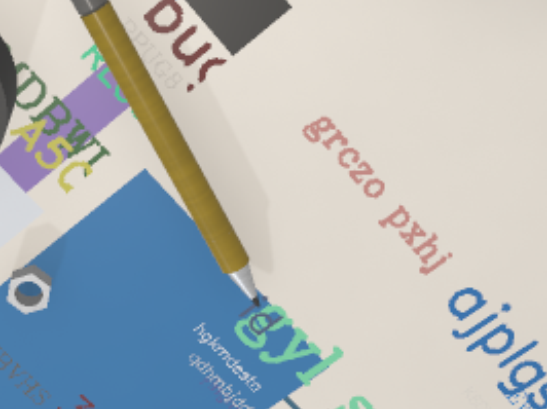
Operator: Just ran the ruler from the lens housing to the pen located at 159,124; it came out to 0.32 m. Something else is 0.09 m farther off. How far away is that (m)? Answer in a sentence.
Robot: That would be 0.41 m.
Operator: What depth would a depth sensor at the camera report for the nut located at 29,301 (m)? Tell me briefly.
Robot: 0.345 m from the camera.
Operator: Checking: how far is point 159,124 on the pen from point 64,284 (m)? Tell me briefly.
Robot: 0.066 m
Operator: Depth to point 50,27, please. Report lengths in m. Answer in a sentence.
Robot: That's 0.315 m.
